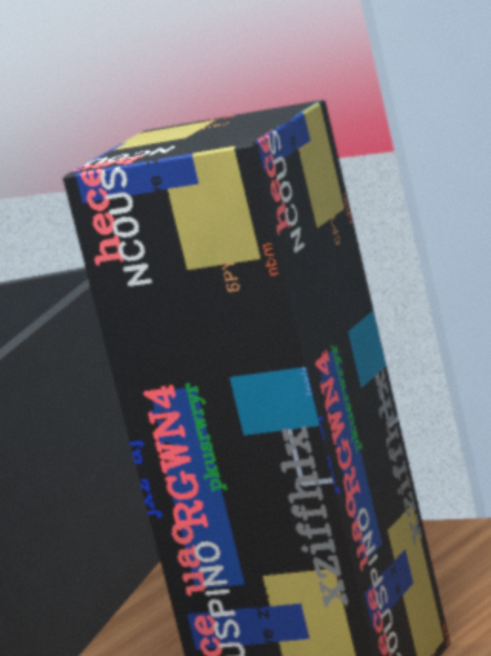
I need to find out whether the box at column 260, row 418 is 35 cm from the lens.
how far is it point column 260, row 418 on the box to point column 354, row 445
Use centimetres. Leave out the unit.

3.7

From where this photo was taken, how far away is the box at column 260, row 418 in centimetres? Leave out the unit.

97.3

